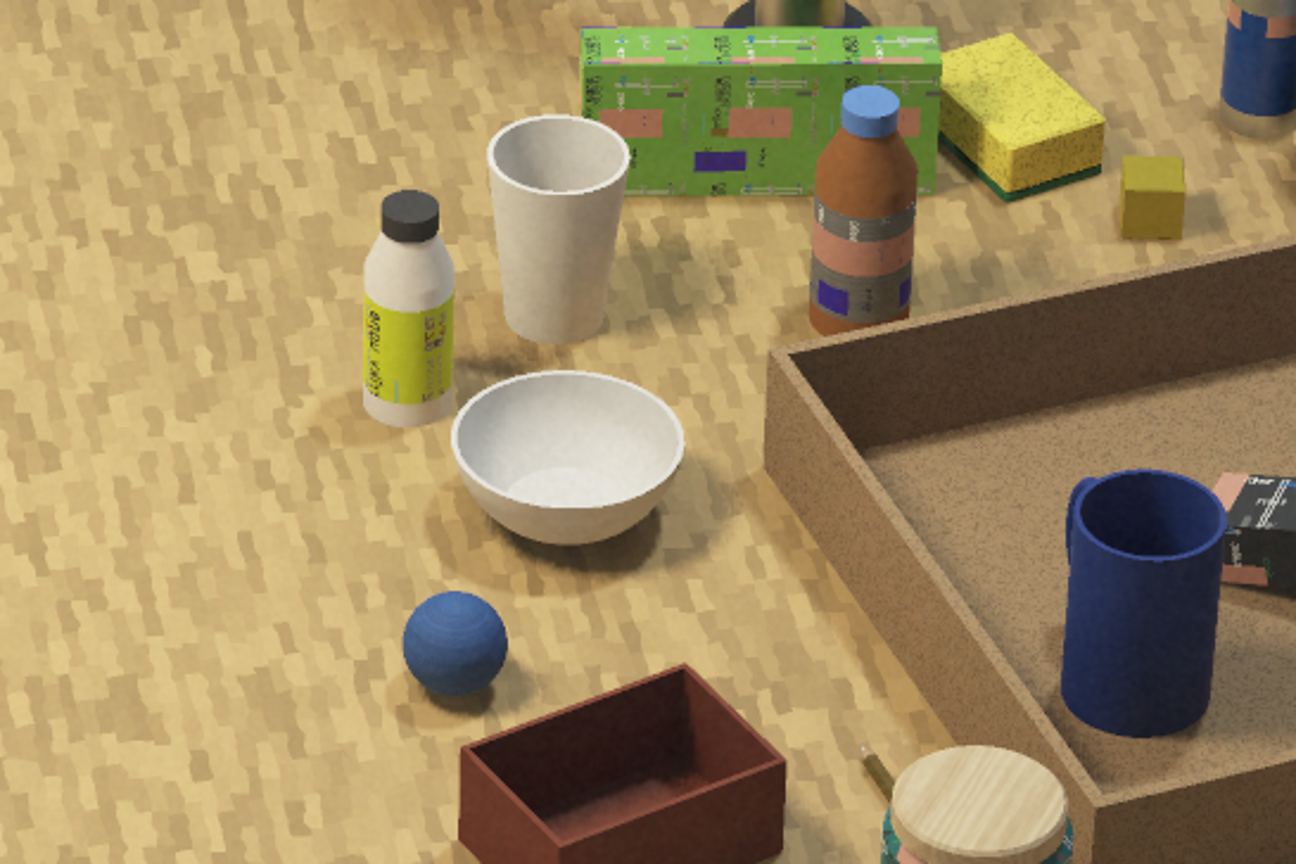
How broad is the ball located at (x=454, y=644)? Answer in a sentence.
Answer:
The width across the ball located at (x=454, y=644) works out to 5 cm.
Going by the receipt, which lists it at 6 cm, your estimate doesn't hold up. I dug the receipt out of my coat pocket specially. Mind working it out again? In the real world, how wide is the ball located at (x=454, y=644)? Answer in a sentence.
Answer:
The width across the ball located at (x=454, y=644) works out to 6 cm.
